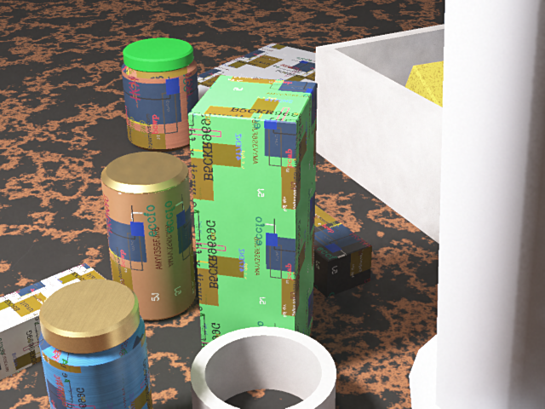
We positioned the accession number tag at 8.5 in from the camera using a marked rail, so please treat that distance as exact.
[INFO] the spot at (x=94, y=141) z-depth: 38.8 in
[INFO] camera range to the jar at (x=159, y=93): 36.1 in
